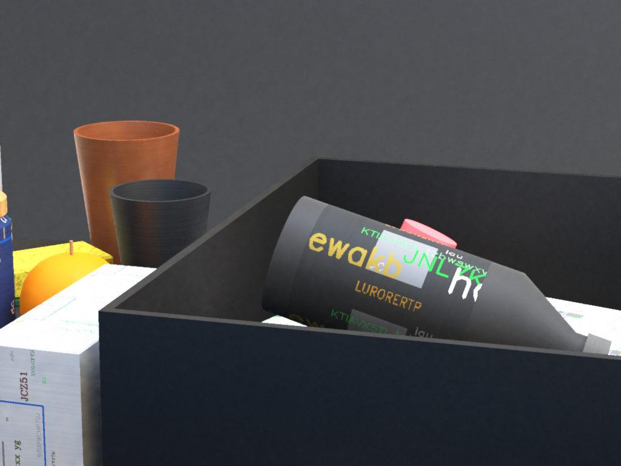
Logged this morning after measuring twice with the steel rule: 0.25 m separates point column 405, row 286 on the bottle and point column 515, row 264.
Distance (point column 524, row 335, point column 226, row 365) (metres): 0.124
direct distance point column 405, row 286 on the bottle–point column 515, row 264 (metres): 0.25
